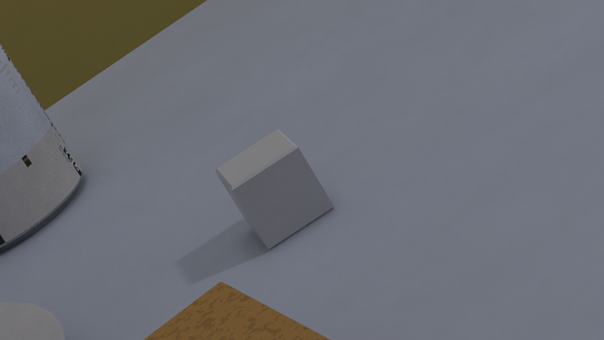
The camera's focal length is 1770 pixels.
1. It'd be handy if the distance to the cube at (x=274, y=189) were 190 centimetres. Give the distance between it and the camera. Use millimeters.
628 mm
